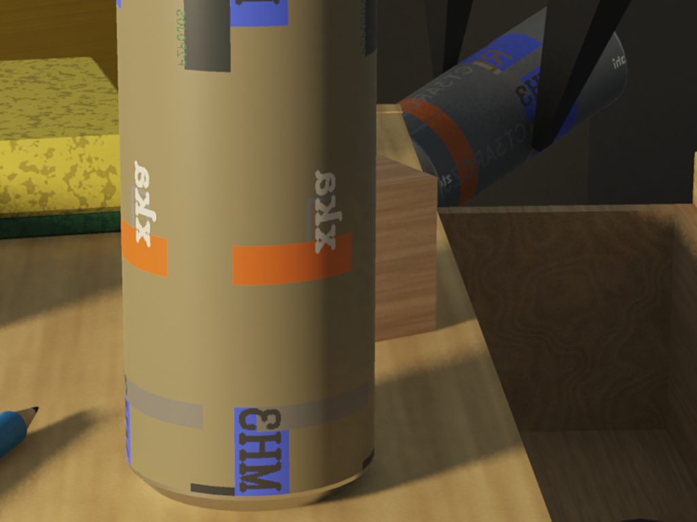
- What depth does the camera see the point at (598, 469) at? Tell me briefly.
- It's roughly 882mm from the lens.
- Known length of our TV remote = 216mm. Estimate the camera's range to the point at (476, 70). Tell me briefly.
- Roughly 1155mm from the viewpoint.
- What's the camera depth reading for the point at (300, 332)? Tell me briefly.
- Approximately 535mm.
